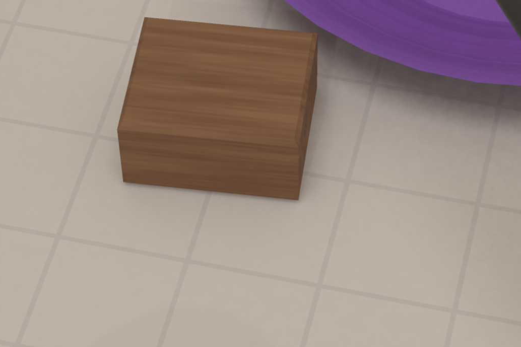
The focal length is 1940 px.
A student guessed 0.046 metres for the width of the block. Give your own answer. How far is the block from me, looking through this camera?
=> 0.516 metres
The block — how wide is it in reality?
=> 0.052 metres
